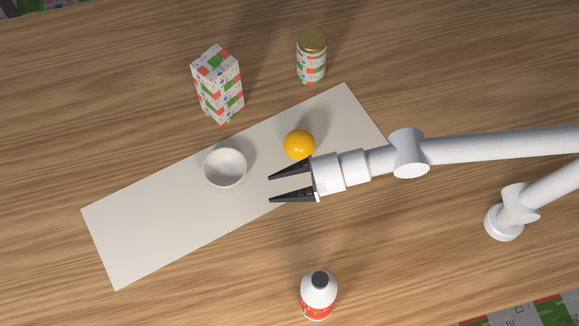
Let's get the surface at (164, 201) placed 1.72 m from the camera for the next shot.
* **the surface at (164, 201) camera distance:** 1.277 m
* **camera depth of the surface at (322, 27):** 1.487 m
